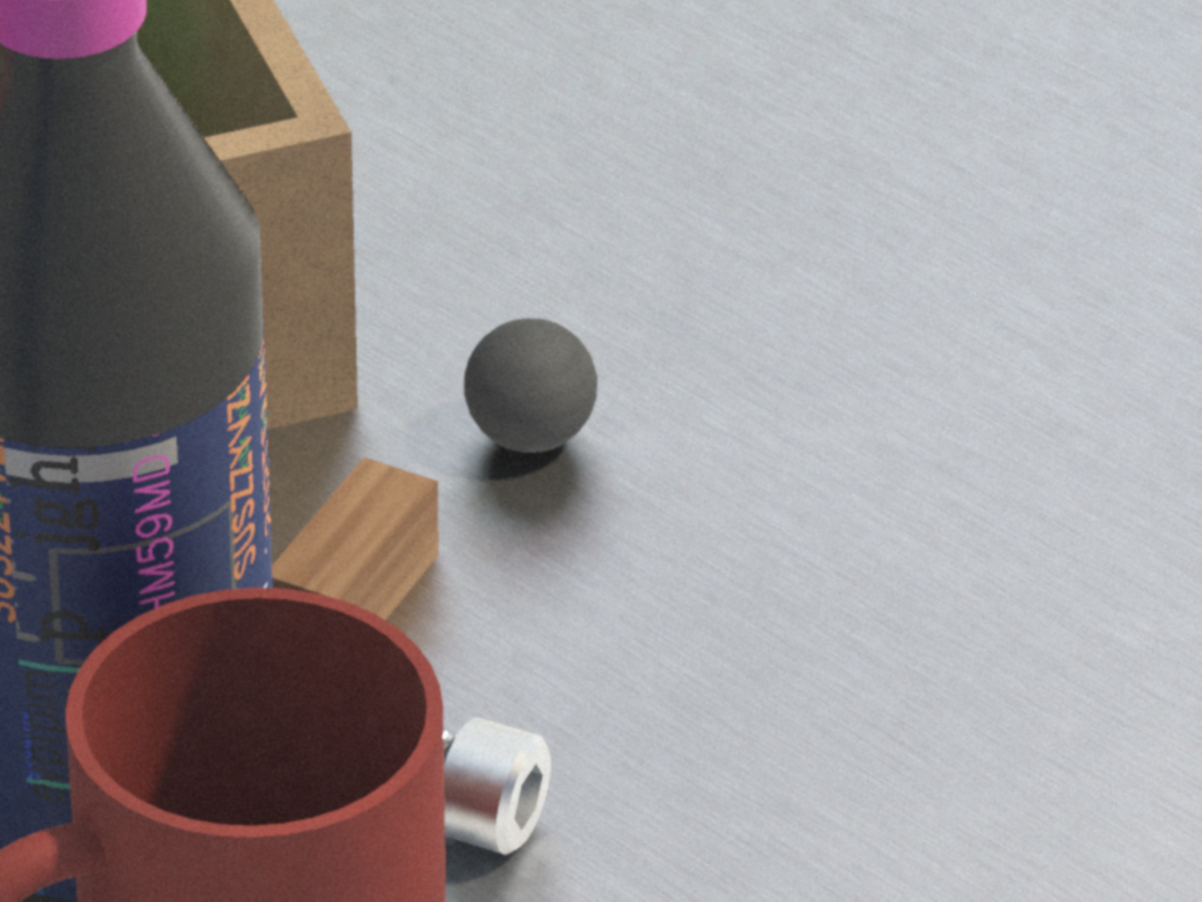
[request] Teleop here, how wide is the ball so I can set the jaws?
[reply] About 2.9 cm.
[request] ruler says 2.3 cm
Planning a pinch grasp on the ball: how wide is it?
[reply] 2.3 cm
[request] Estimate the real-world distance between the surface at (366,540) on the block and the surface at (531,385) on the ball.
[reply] It comes to 4.7 cm.
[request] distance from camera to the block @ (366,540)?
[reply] 106 cm from the camera.
